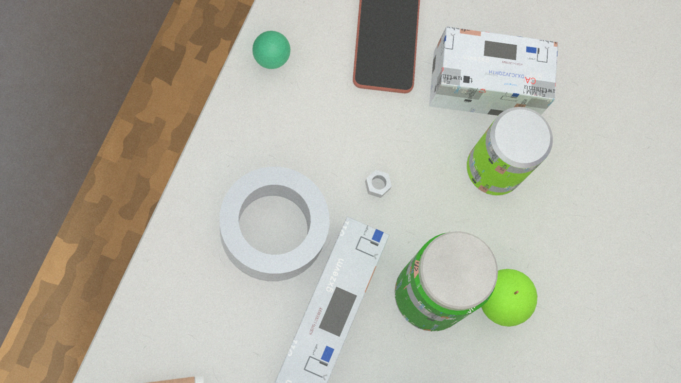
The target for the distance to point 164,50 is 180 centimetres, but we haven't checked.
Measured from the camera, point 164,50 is 206 centimetres away.
